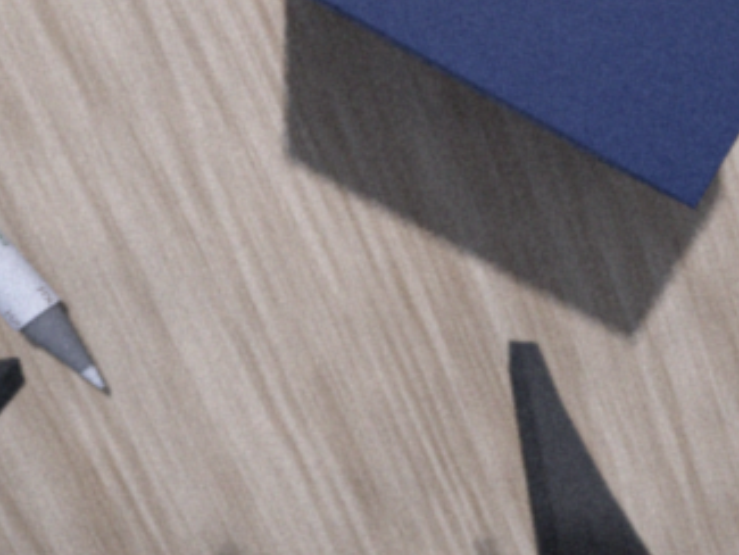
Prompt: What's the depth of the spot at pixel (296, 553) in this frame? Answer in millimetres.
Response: approximately 263 mm

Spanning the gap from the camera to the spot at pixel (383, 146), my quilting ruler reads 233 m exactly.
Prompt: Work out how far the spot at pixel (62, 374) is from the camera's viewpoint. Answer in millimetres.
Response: approximately 255 mm

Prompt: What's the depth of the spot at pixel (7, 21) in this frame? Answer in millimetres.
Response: approximately 233 mm

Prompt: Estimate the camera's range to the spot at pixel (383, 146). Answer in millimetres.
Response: About 233 mm, going by the photo. Is 233 m a typo?

